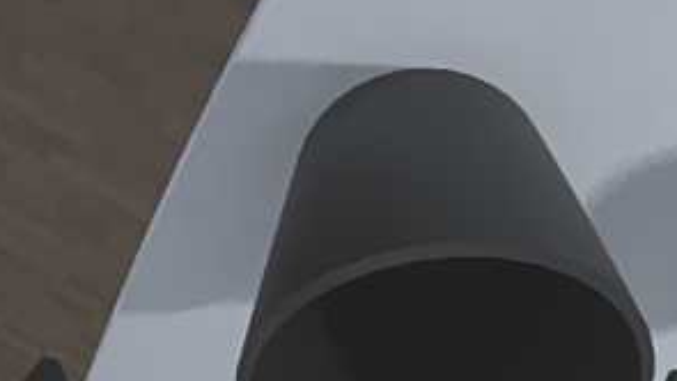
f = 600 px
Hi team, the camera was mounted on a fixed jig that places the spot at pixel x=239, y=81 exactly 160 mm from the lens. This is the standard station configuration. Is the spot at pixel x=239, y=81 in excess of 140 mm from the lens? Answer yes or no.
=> yes
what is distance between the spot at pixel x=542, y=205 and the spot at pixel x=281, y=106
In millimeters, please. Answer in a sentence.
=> In the real scene, the spot at pixel x=542, y=205 and the spot at pixel x=281, y=106 are separated by 87 mm, point to point.
